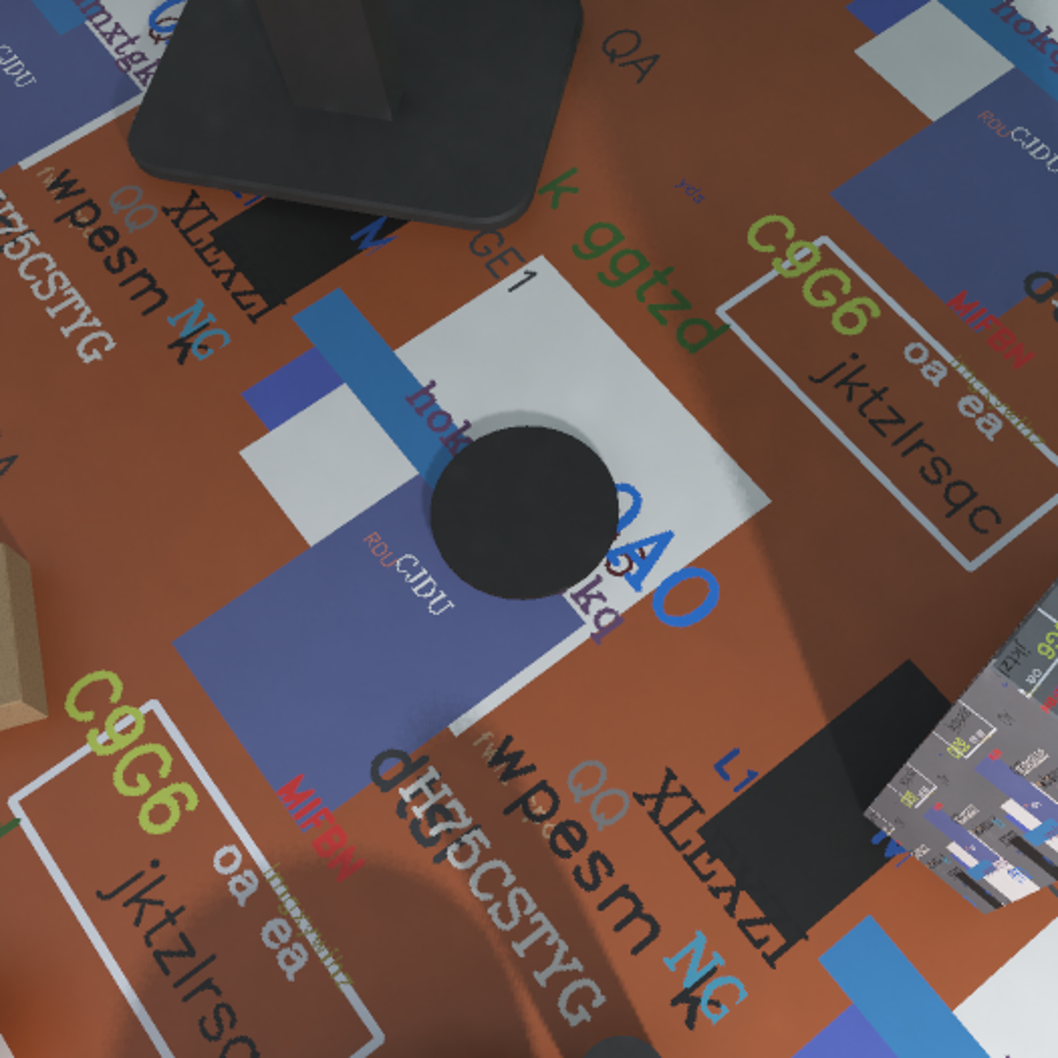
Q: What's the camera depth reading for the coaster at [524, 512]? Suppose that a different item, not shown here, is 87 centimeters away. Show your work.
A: Actual span ~ 8.7 cm
Edge pixels: (430, 512), (617, 512)
Span in pixels = 617 - 430 = 187 px
Focal length ~ 1210 px
Depth = focal length * actual span / span in pixels = 1210 * 8.7 / 187 = 56.3 cm
